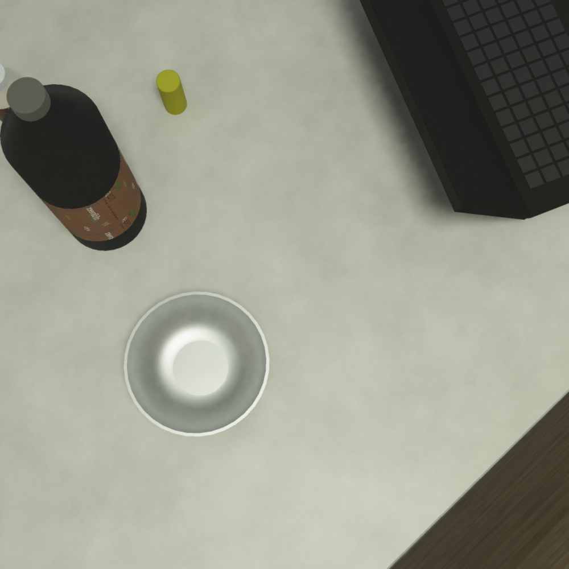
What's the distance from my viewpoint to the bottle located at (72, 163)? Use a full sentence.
In camera coordinates, the bottle located at (72, 163) has a depth of 80.3 cm.
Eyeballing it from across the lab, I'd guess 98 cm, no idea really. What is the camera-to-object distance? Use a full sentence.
The z-distance from the camera to the bottle located at (72, 163) is 80.3 cm.
